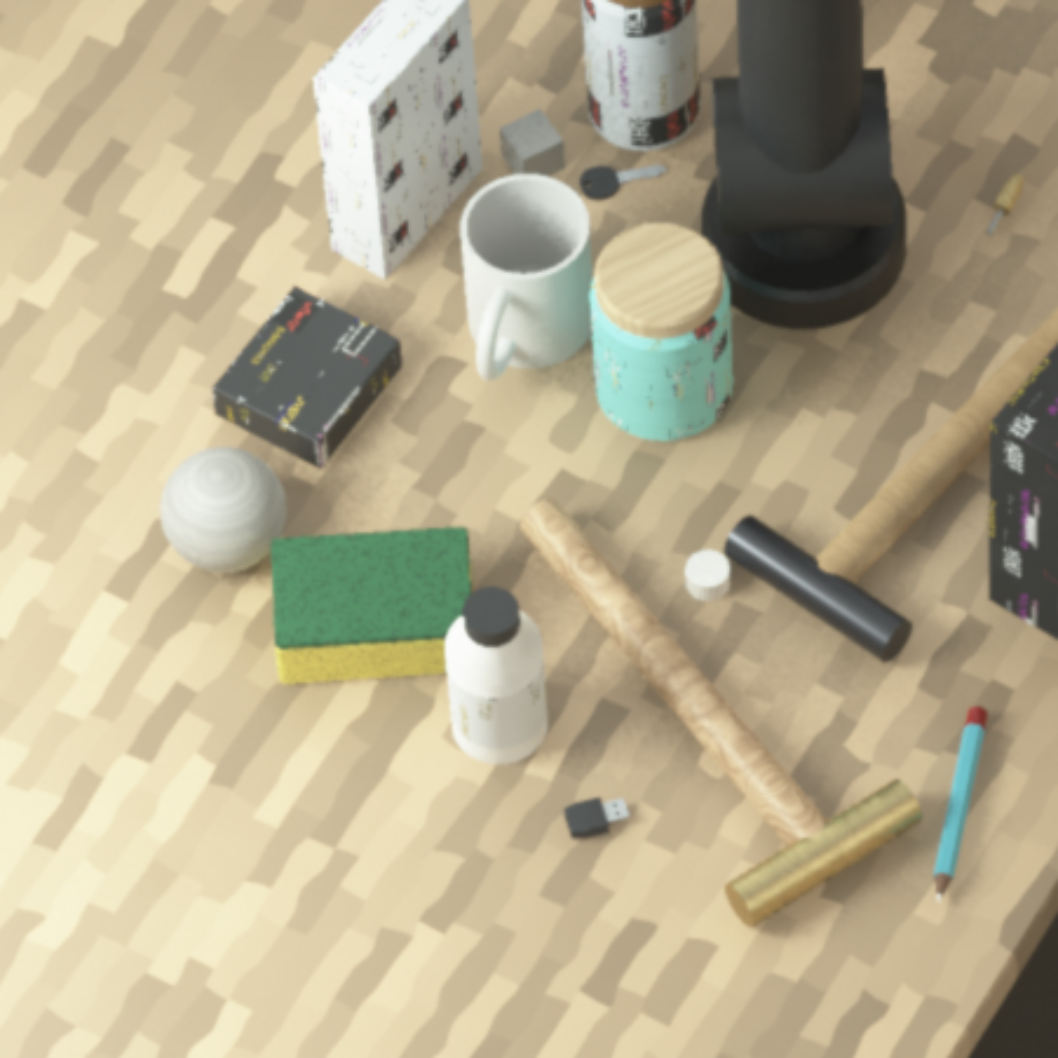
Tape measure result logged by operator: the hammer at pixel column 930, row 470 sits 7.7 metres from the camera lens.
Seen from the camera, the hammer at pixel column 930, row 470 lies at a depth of 7.7 metres.
